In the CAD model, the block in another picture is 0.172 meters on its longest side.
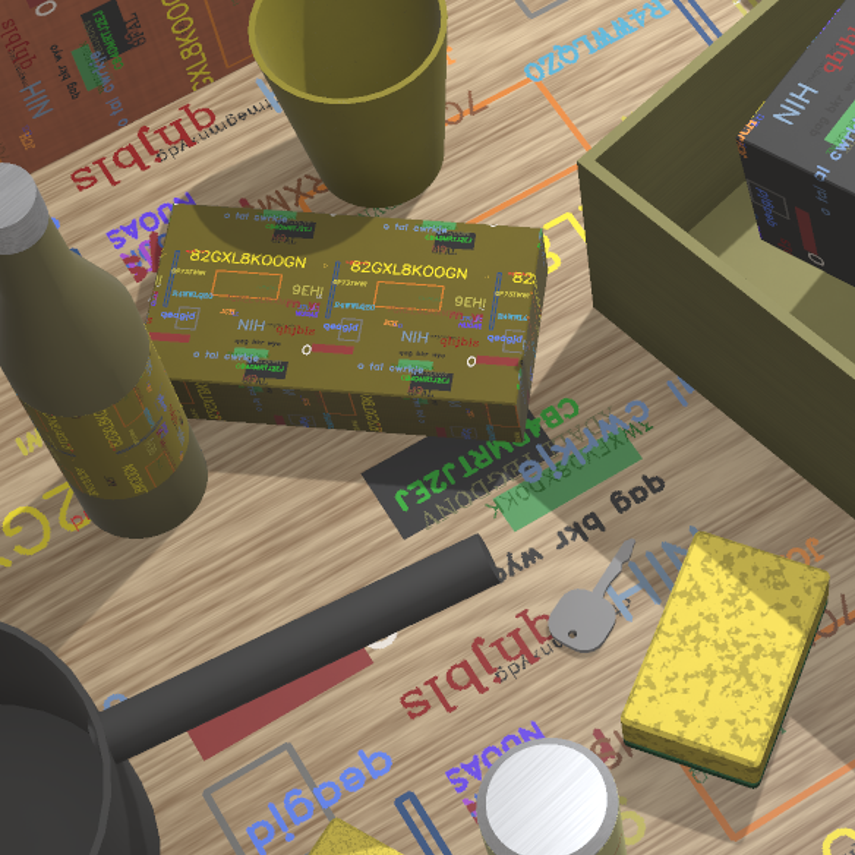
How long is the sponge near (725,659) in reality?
0.101 meters
